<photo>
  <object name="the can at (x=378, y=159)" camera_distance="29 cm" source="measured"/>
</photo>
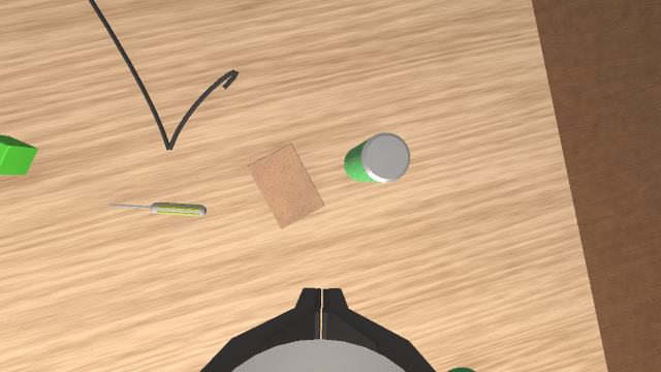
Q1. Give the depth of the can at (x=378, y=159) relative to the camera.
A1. 29 cm

